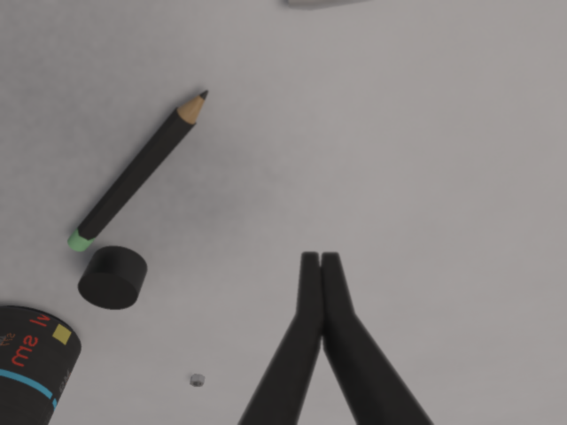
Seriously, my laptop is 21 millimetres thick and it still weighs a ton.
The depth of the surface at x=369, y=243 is 194 millimetres.
